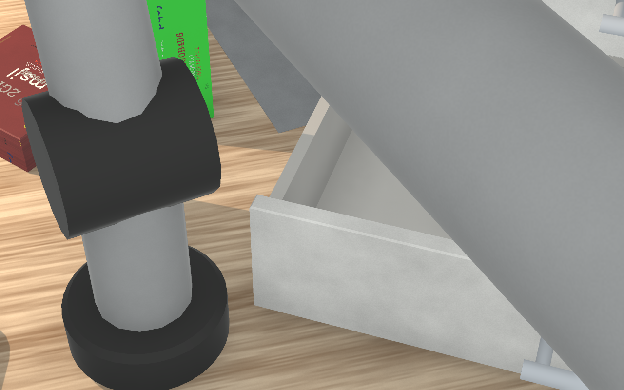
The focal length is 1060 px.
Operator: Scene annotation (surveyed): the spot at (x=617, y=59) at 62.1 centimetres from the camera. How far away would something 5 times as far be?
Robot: It works out to 310.5 centimetres.
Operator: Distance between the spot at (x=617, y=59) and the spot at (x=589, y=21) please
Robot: In the real scene, the spot at (x=617, y=59) and the spot at (x=589, y=21) are separated by 12.7 centimetres, point to point.
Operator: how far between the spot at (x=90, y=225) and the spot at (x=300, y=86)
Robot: The direct distance between the spot at (x=90, y=225) and the spot at (x=300, y=86) works out to 25.1 centimetres.
